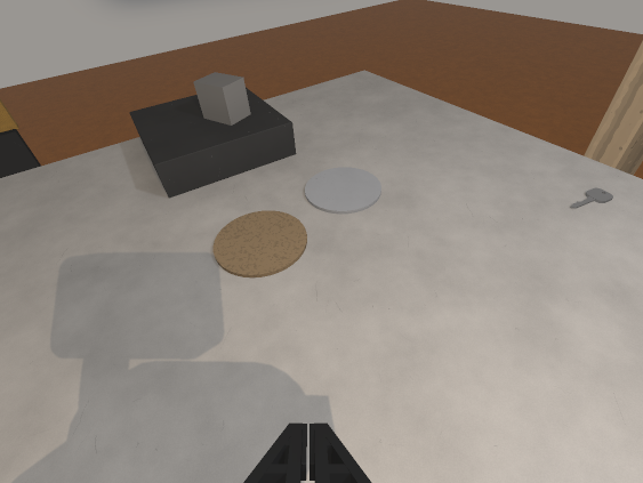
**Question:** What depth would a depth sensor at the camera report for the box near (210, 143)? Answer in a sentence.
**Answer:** It's roughly 42 cm from the lens.

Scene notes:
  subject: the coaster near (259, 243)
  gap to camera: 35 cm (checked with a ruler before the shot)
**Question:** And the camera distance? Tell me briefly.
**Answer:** 35 cm, going by the figure you gave.

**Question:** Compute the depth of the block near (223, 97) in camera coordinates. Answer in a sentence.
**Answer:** That's 43 cm.

